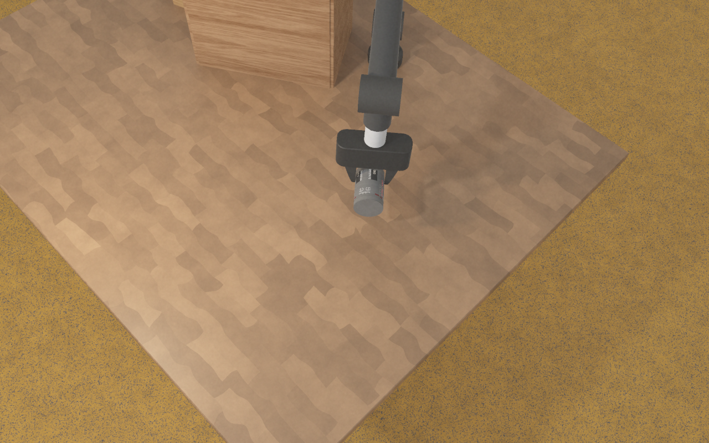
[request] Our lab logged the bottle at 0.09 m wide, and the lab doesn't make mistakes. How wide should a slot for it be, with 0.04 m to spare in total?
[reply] 0.13 m
